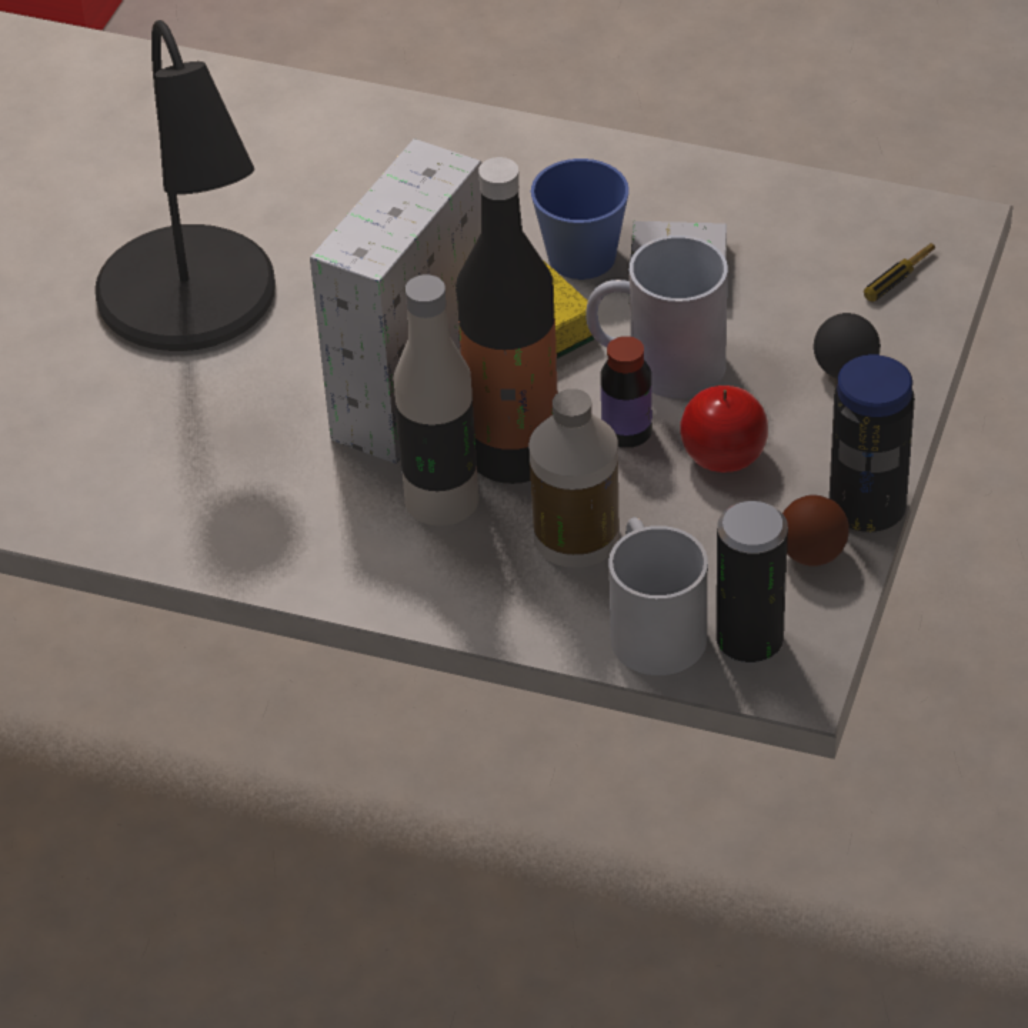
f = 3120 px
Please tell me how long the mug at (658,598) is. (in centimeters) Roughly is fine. Approx. 11 centimeters.
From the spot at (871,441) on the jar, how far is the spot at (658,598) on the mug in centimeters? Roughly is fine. Approx. 22 centimeters.
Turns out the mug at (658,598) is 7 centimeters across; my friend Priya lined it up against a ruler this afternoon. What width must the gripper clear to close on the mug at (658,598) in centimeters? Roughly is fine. 7 centimeters.
